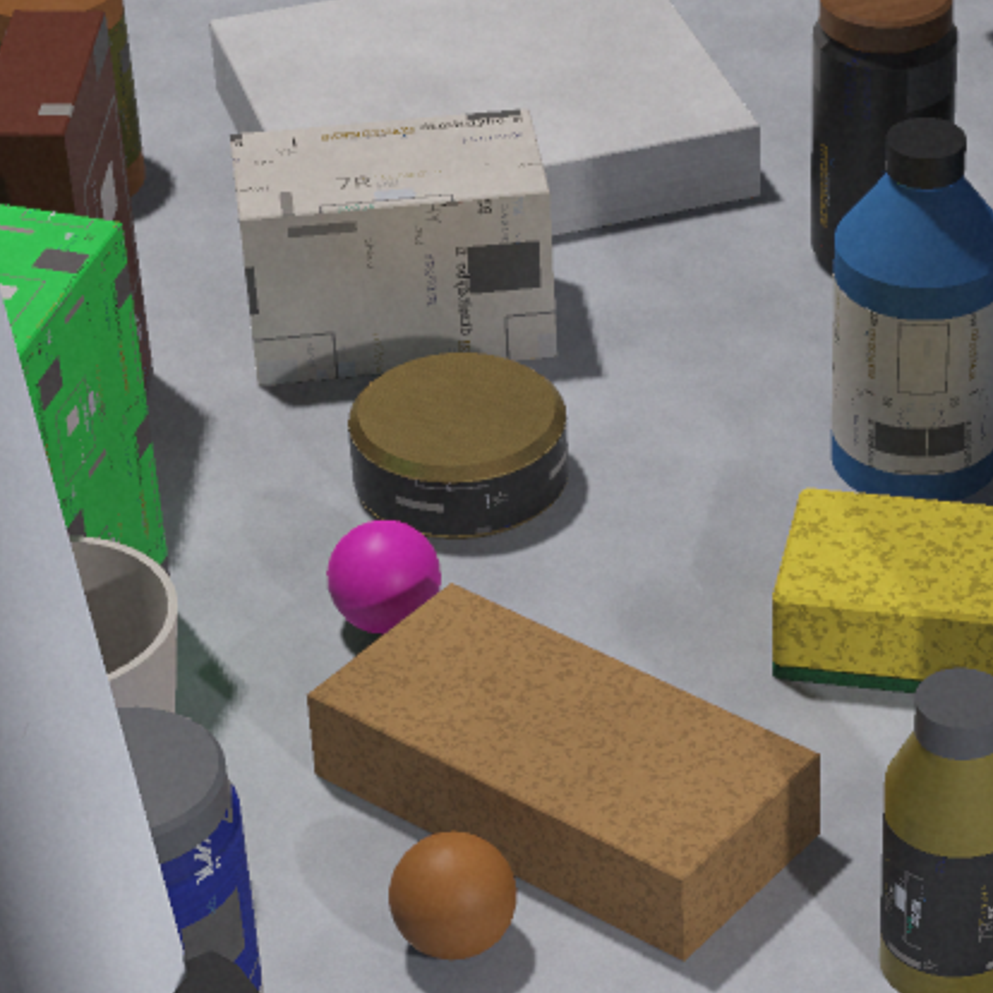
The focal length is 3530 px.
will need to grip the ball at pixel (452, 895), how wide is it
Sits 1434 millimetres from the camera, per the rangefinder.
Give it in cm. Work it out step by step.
Depth ≈ 143.4 cm (from the question)
Endpoints: (389, 895), (514, 895)
Apparent span = 514 - 389 = 125 px
True span = depth * apparent span / focal length = 143.4 * 125 / 3530 = 5.1 cm
